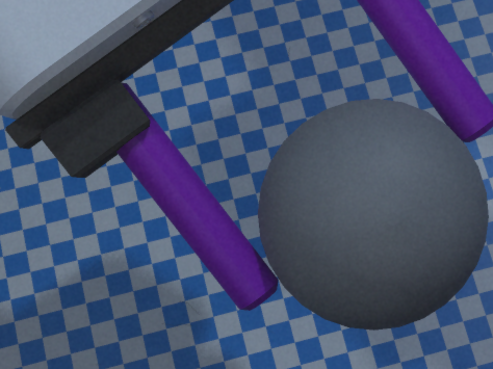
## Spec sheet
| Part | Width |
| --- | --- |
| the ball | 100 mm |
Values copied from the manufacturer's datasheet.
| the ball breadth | 100 mm |
